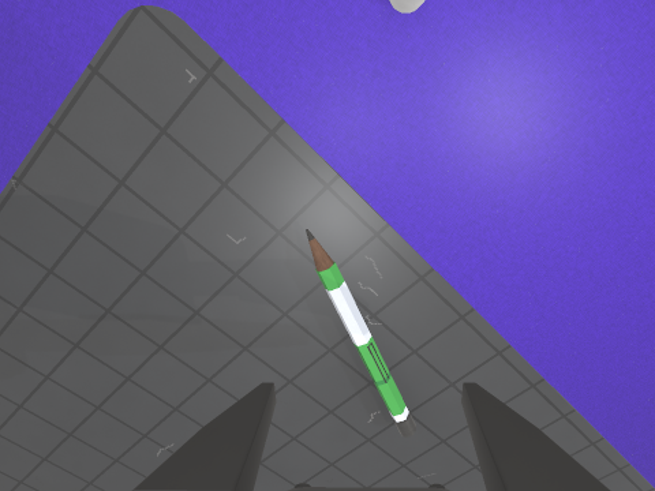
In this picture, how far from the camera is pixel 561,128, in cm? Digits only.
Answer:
98.3
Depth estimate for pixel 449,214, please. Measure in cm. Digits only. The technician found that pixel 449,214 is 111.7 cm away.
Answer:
111.7
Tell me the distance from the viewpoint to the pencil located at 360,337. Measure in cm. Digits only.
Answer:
17.6
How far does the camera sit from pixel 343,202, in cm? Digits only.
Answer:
15.8
